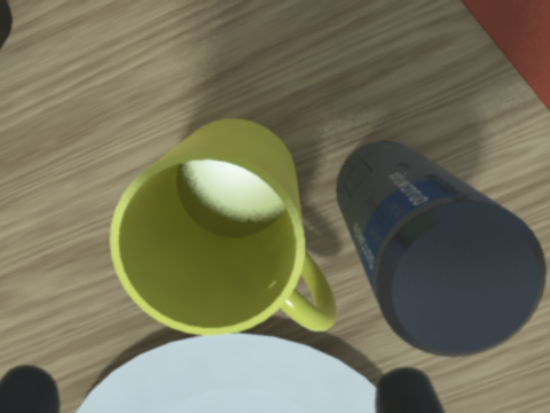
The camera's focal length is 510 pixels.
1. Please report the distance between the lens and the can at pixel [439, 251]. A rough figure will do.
6 in
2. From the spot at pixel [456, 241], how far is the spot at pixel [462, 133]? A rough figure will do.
6 in
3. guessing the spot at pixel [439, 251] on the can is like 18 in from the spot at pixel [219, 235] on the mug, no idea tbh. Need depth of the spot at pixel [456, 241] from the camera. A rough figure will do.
6 in
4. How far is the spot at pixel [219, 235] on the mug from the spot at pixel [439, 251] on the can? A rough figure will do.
6 in
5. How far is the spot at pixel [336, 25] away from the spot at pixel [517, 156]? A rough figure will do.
5 in
